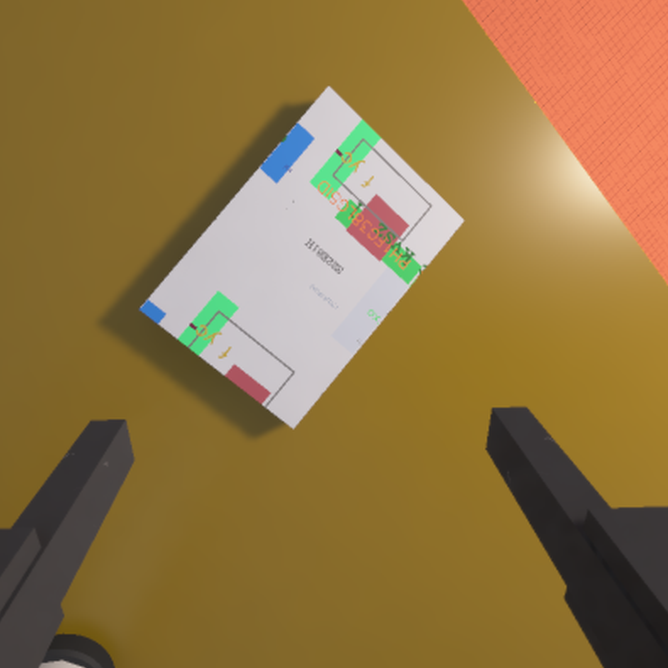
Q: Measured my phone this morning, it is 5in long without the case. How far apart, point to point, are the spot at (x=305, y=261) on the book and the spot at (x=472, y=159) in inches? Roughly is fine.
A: 7in
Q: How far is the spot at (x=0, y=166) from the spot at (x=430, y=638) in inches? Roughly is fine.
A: 23in
